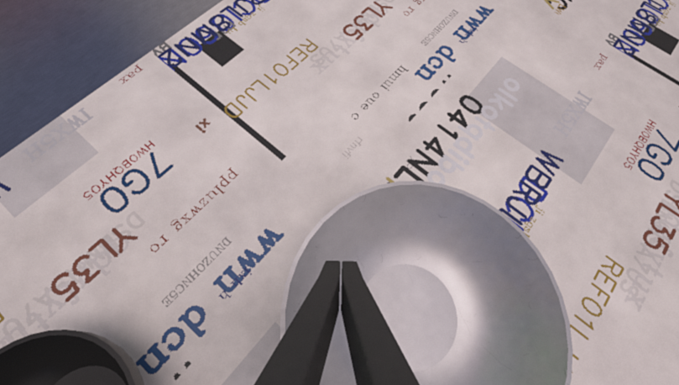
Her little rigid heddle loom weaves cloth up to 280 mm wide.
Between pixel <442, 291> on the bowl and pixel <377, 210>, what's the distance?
86 mm.

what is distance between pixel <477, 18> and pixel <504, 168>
188 mm.

